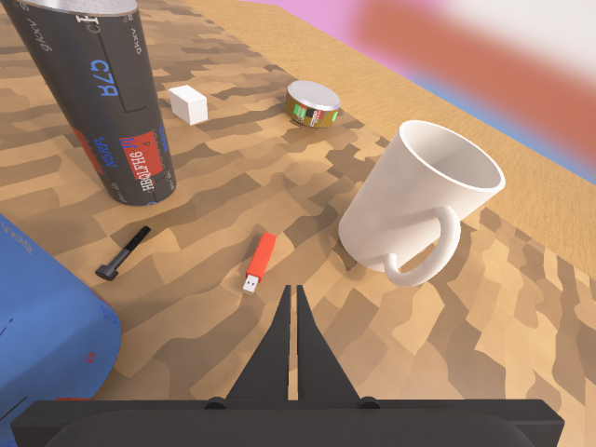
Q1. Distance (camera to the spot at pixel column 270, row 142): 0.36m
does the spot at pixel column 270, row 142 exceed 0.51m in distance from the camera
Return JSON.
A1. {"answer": false}

